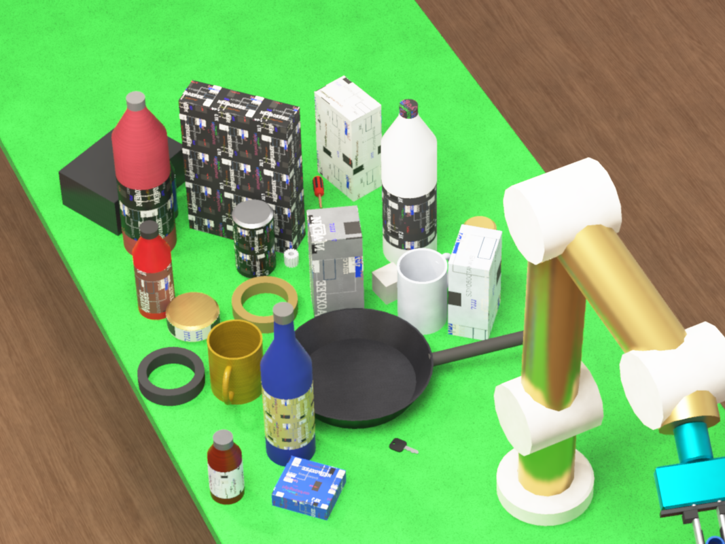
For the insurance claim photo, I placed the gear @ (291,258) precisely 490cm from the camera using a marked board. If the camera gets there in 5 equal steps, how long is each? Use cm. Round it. 98cm.
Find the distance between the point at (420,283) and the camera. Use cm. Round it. 470cm.
